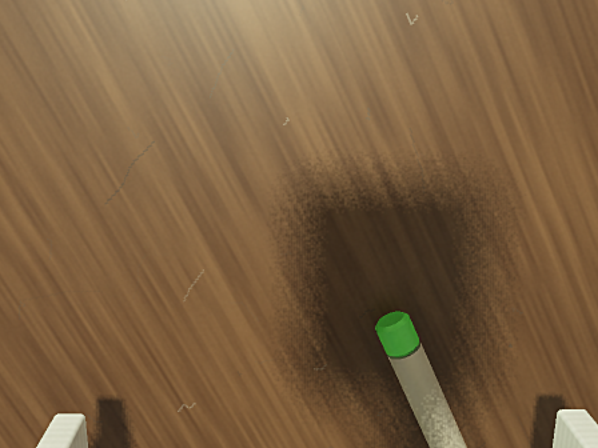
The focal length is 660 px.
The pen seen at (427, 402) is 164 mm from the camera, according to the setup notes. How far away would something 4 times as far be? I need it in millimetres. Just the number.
656
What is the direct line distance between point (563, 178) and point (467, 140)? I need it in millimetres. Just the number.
25
